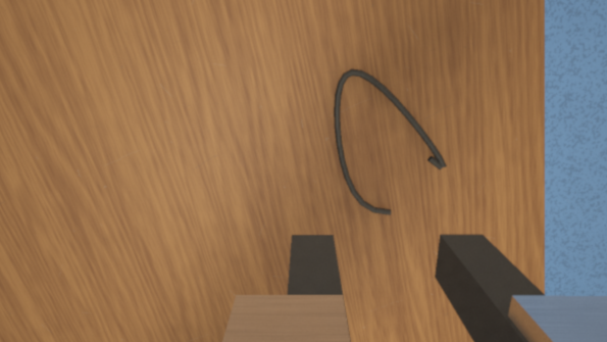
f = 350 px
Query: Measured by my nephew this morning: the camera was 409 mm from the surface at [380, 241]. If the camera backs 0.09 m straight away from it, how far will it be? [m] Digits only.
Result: 0.499
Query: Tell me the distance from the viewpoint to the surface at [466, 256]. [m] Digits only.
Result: 0.115
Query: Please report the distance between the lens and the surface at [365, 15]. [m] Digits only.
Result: 0.335
